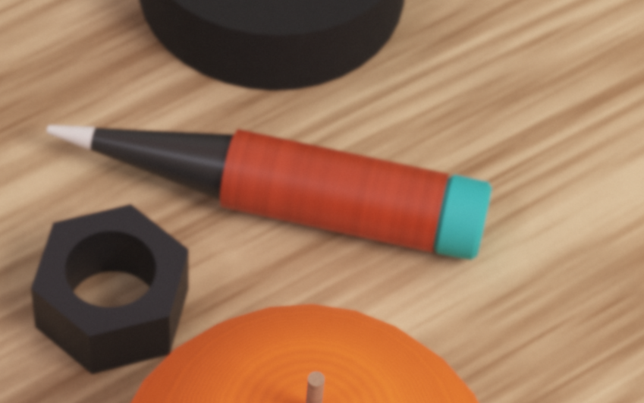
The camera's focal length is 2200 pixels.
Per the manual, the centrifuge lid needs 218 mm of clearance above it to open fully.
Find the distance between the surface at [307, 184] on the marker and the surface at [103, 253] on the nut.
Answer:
40 mm
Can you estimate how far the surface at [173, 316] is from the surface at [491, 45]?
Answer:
97 mm
